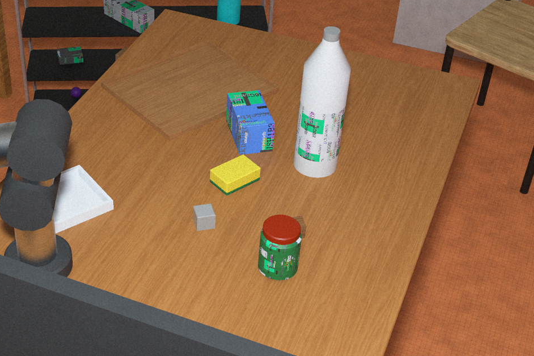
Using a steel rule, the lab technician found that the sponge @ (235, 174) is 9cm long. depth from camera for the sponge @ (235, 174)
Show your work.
Actual span ≈ 9.0 cm (your figure)
Edge pixels: (213, 184), (256, 164)
Apparent span = √((256 - 213)² + (184 - 164)²) = 47 px
Focal length ≈ 920 px
Depth = focal length · actual span / apparent span = 920 · 9.0 / 47 = 176.2 cm
